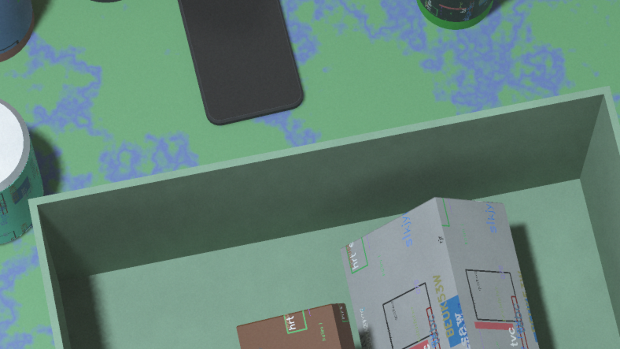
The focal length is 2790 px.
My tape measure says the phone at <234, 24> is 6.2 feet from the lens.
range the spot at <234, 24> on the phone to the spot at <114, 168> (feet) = 0.4
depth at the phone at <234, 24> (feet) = 6.2
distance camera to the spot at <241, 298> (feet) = 6
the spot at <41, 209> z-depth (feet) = 5.6
